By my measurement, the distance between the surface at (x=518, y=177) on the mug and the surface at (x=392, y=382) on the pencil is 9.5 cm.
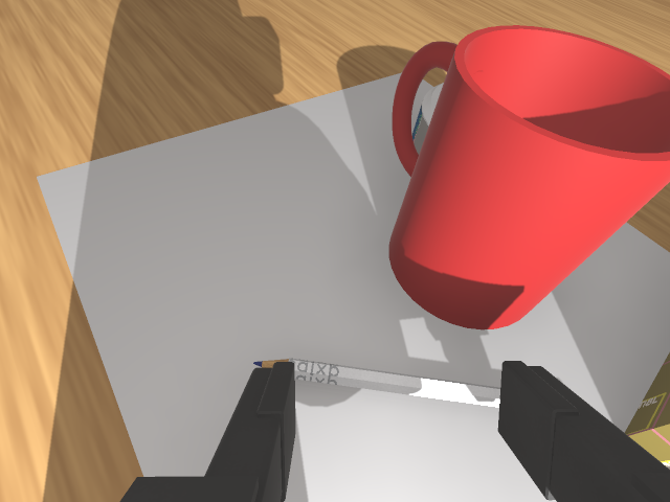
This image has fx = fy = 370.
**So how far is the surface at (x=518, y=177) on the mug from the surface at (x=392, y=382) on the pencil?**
9.5 cm

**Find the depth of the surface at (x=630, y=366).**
18.3 cm

